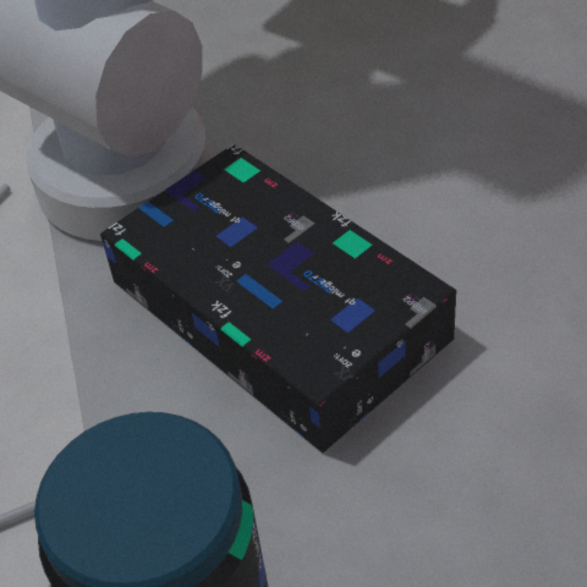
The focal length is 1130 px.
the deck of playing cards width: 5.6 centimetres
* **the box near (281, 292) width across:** 11 centimetres.
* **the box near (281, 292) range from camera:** 57 centimetres.
